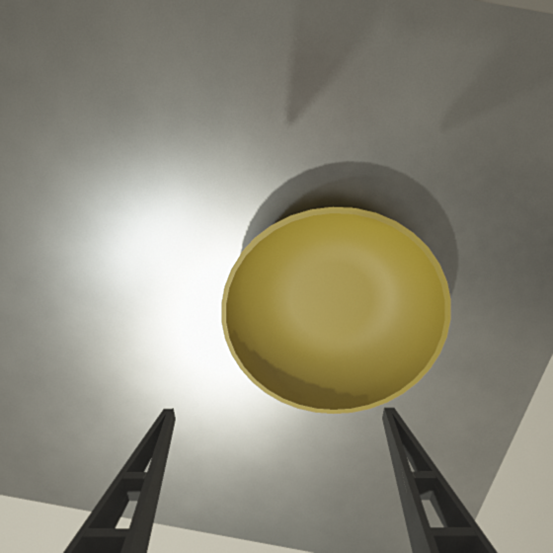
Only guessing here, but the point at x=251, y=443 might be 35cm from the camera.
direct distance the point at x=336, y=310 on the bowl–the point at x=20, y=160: 20.2cm
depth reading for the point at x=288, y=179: 23.5cm
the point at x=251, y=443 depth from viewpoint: 30.3cm
